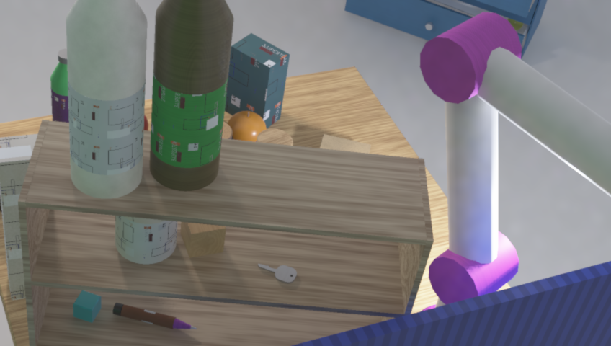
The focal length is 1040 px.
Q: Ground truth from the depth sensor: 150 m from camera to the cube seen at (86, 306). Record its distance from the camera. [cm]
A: Roughly 146.8 cm. The 150 m figure must have the wrong number or unit.
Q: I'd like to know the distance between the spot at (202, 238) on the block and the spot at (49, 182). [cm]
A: They're about 22.5 cm apart.
